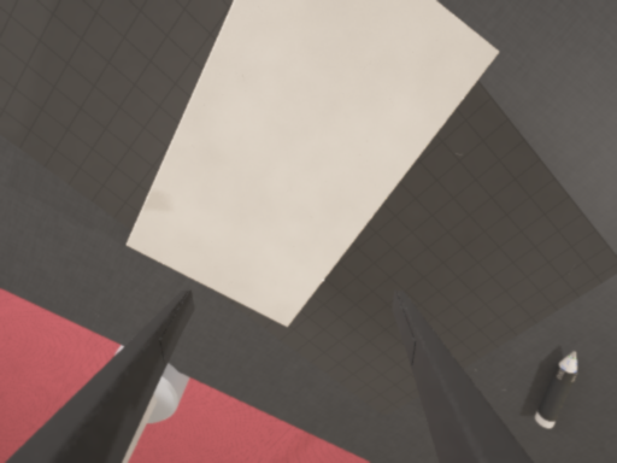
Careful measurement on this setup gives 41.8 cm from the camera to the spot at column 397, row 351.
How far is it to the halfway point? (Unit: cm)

That would be 20.9 cm.

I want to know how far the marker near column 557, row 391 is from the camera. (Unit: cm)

Depth: 41.4 cm.

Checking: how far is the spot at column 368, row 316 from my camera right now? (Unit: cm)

39.7 cm from the camera.

